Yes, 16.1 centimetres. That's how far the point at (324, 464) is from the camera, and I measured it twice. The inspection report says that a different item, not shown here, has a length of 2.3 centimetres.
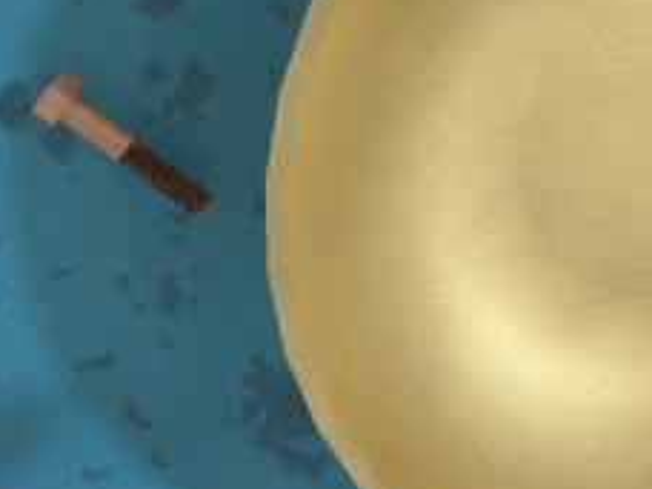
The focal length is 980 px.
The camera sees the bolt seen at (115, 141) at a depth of 13.4 centimetres.
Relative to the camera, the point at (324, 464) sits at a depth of 16.1 centimetres.
